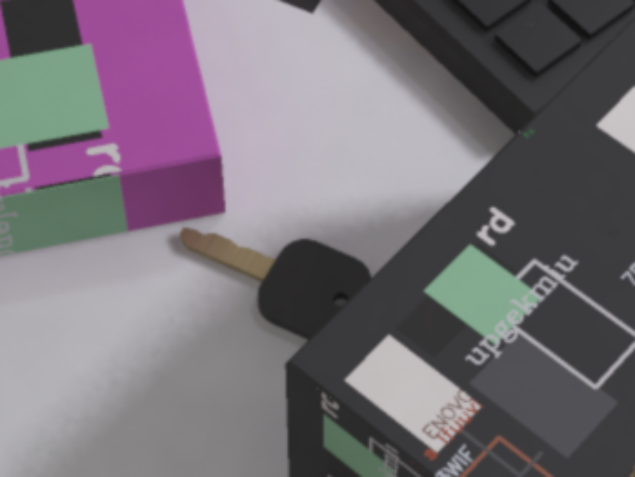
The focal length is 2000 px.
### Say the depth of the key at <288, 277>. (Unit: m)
0.499 meters.

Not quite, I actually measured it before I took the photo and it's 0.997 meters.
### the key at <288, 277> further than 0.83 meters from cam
Yep.

